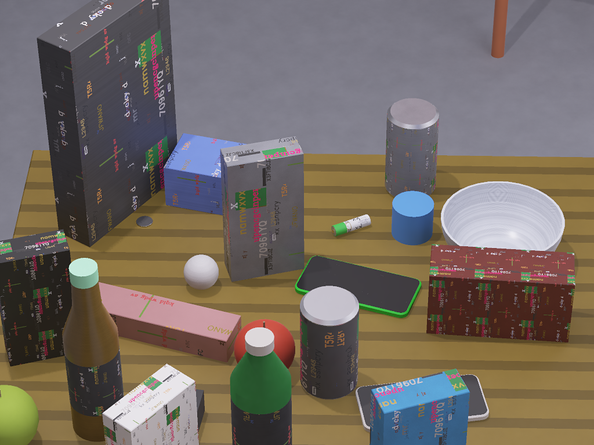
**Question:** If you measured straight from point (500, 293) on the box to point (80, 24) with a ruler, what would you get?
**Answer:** That's roughly 1.9 feet.

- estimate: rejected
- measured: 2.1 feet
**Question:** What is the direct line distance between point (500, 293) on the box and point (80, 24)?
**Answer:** Straight line: 2.1 feet.

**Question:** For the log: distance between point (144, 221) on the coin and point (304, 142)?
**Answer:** Straight line: 5 feet.

